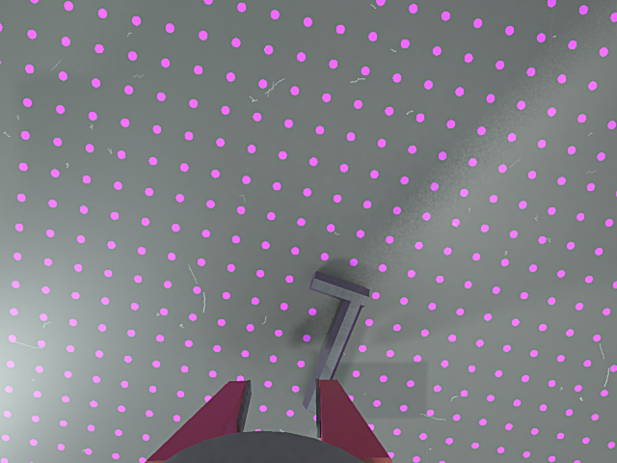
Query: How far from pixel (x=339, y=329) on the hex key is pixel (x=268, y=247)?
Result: 39 mm
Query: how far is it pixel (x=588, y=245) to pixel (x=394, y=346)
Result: 79 mm
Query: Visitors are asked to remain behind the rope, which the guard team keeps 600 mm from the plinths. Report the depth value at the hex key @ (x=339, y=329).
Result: 152 mm
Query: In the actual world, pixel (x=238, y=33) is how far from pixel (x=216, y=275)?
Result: 82 mm
